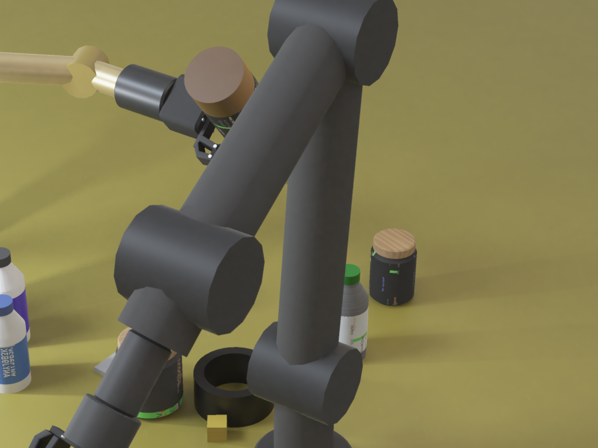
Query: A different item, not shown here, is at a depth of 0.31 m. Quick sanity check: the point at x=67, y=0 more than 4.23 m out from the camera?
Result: no
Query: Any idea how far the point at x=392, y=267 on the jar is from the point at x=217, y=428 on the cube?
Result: around 0.37 m
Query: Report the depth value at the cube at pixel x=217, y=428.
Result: around 1.75 m
